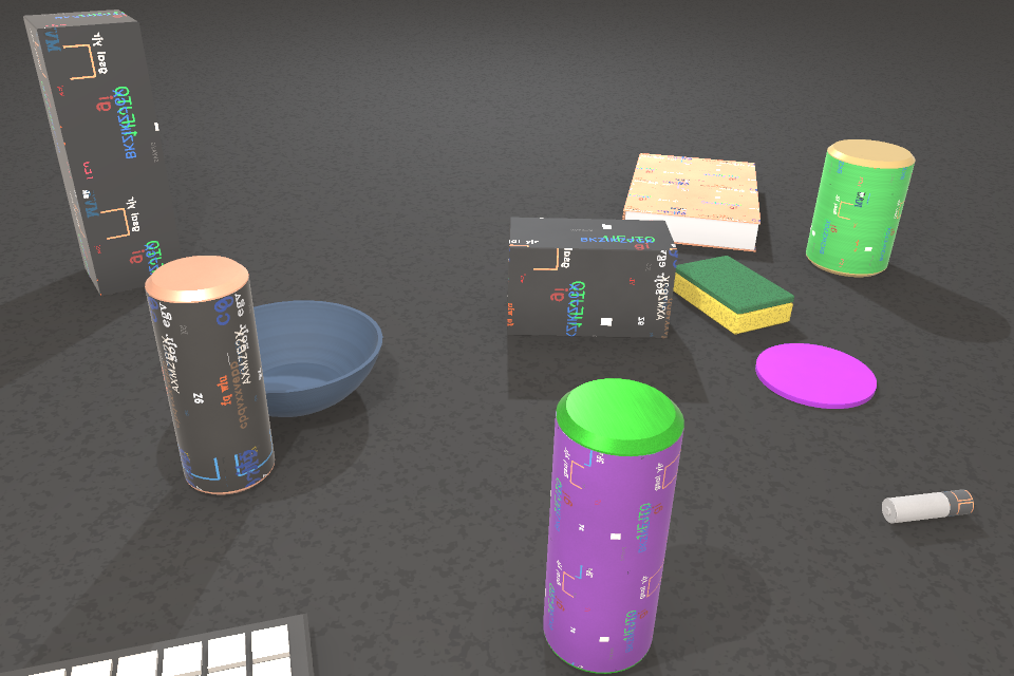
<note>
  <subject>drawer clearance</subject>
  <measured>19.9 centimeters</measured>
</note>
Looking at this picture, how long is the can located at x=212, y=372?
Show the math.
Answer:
Depth ≈ 48.0 cm
Opposite edges: (192, 257), (238, 491)
Apparent size = √((238 - 192)² + (491 - 257)²) = 238 px
Focal length ≈ 850 px
Real size = depth · apparent size / focal length = 48.0 · 238 / 850 = 13.4 cm
